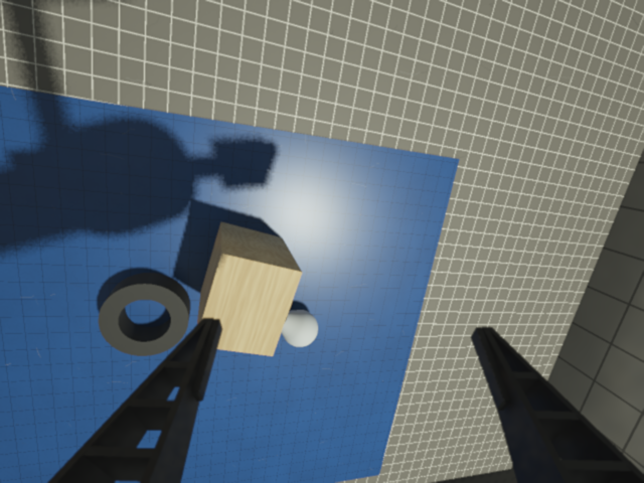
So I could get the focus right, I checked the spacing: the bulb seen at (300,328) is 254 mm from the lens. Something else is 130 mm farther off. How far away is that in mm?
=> 384 mm
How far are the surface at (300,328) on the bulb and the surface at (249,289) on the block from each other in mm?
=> About 79 mm
